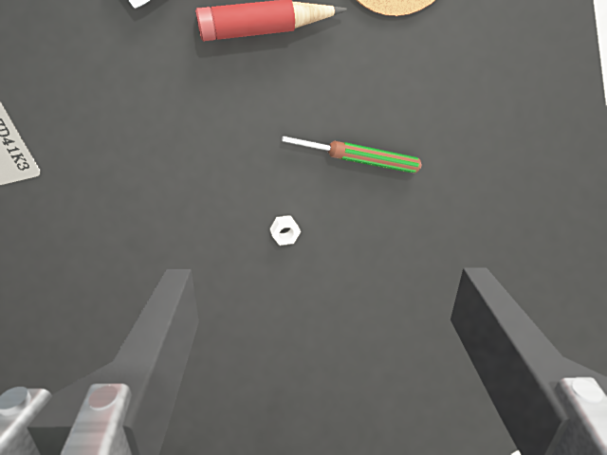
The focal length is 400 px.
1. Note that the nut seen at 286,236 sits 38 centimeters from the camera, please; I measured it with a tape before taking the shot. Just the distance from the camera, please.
38 centimeters.
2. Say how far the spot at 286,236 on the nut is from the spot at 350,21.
19 centimeters.
